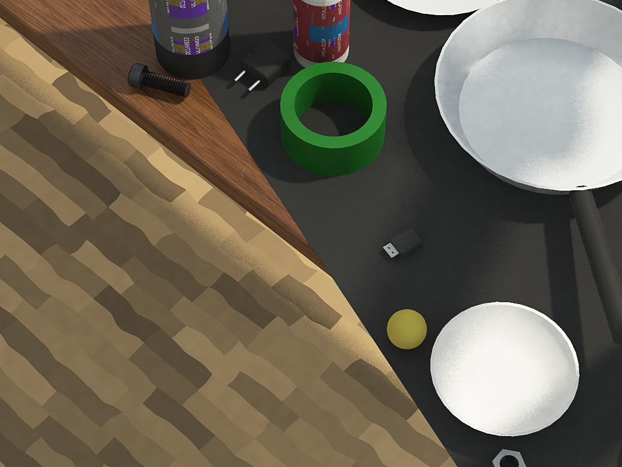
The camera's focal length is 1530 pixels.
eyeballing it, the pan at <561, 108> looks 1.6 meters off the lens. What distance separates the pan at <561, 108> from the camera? 1.53 meters.
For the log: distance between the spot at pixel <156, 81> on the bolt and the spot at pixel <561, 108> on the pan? It's about 0.41 meters.
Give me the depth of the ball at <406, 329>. Close to 1.36 meters.
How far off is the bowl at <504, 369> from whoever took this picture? Looks like 1.38 meters.
